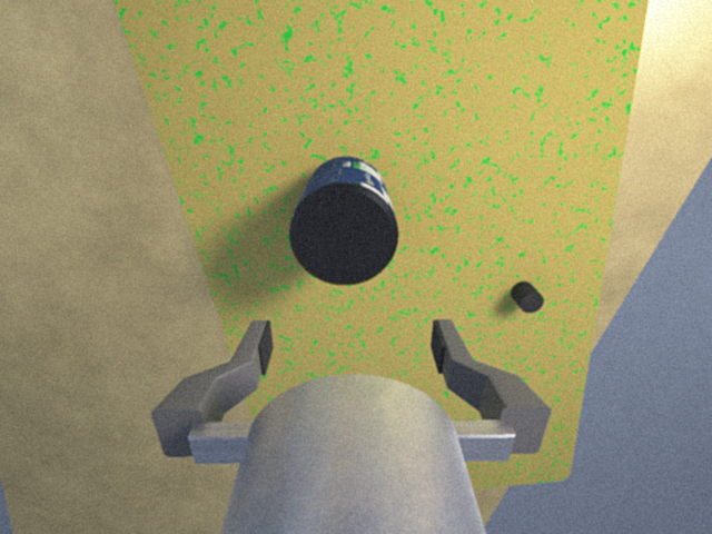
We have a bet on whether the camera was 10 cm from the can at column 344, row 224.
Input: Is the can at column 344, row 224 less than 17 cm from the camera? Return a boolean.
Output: false
